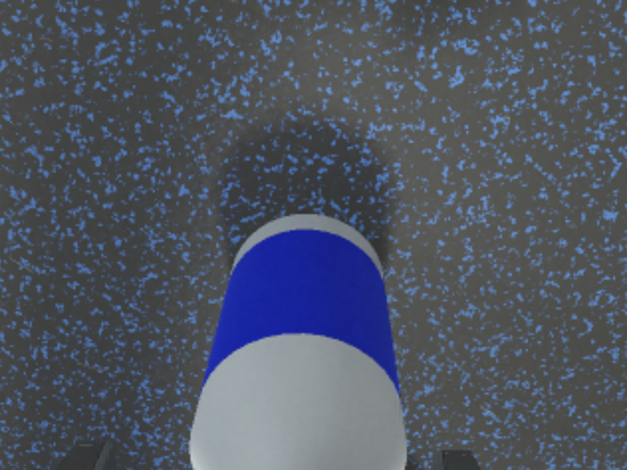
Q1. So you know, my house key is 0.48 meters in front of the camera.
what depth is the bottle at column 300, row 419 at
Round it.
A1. 0.19 meters

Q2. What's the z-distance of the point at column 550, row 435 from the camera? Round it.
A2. 0.34 meters

